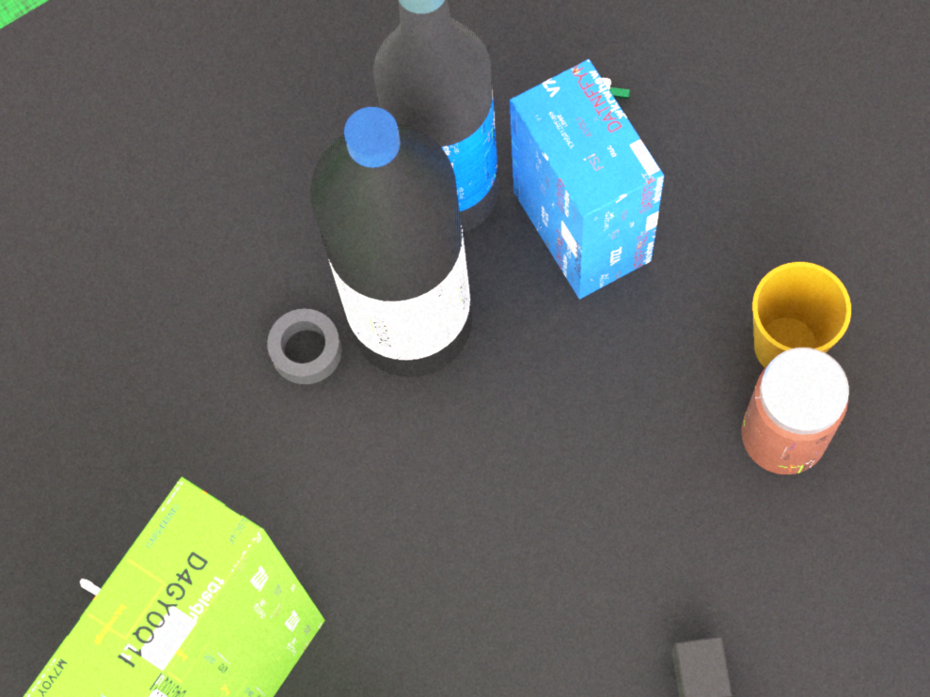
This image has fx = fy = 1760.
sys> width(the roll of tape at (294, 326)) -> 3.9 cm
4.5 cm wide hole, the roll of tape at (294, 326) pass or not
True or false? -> True
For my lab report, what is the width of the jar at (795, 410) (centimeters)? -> 4.6 cm
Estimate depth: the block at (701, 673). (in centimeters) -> 91 cm
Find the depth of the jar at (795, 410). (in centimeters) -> 89.1 cm
